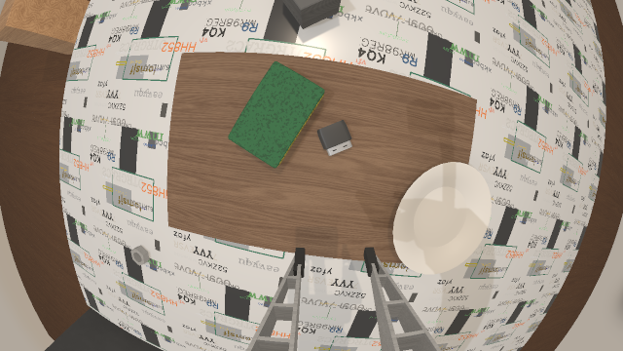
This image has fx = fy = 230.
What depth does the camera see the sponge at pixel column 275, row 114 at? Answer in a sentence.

Seen from the camera, the sponge at pixel column 275, row 114 lies at a depth of 21.2 cm.

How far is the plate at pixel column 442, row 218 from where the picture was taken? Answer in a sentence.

The plate at pixel column 442, row 218 has a depth from the camera of 25.2 cm.

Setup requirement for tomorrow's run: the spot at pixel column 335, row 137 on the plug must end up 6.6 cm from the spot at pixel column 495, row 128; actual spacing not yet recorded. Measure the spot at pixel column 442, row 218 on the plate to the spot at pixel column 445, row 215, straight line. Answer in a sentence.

From the spot at pixel column 442, row 218 on the plate to the spot at pixel column 445, row 215 it is 0.5 cm.

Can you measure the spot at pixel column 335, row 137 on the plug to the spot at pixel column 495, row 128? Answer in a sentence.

A straight line from the spot at pixel column 335, row 137 on the plug to the spot at pixel column 495, row 128 would be 22.2 cm long.

